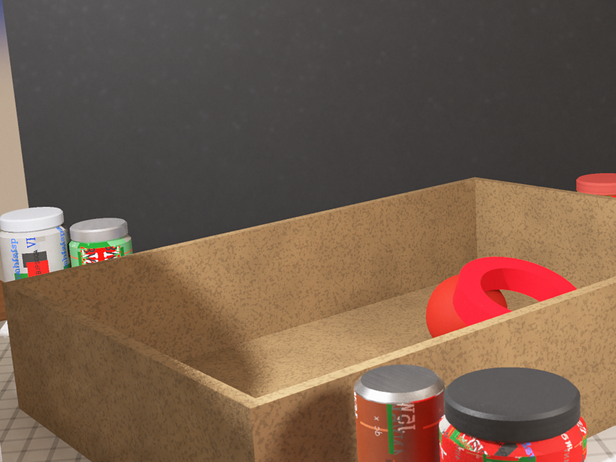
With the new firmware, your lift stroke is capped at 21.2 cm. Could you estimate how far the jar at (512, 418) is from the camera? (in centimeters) 52.2
